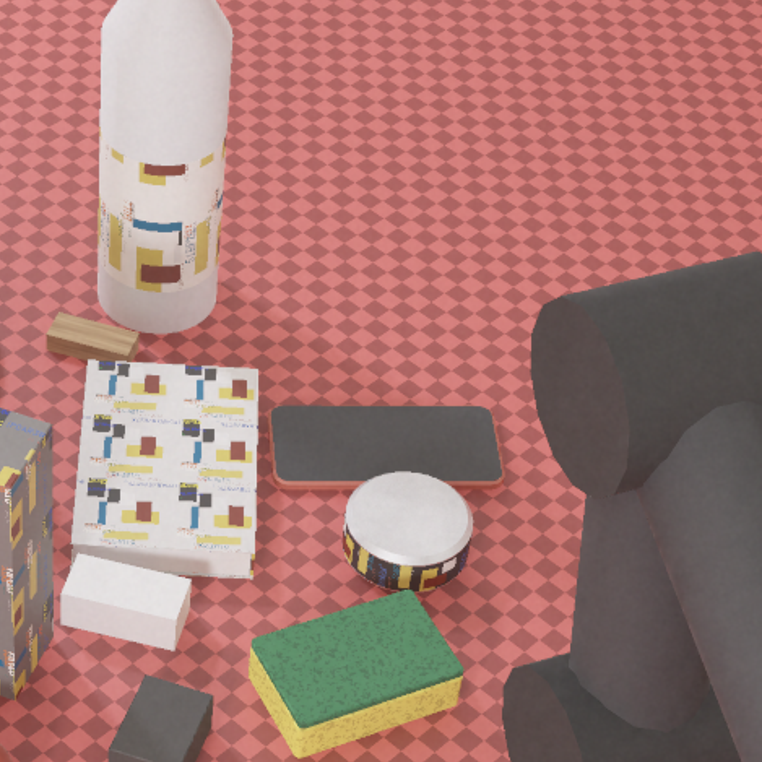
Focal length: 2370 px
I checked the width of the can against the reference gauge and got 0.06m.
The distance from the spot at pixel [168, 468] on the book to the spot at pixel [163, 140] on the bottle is 0.16m.
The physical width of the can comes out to 0.06m.
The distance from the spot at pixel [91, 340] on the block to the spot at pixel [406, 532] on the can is 0.21m.
